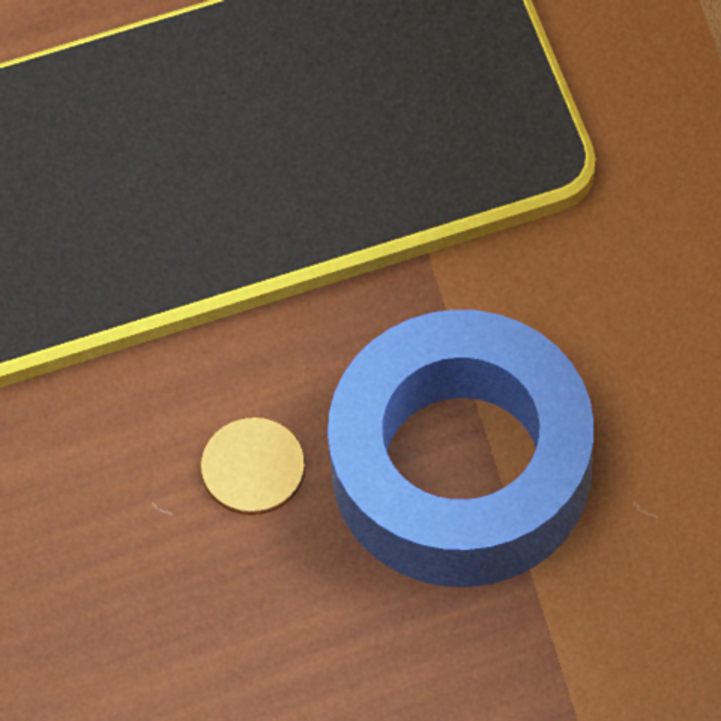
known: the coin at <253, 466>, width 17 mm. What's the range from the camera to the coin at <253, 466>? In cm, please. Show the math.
True size ≈ 1.7 cm (as stated)
Edges: (202, 466), (304, 466)
Size in pixels = 304 - 202 = 102 px
Focal length ≈ 4080 px
Depth = focal length · true size / size in pixels = 4080 · 1.7 / 102 = 68.0 cm
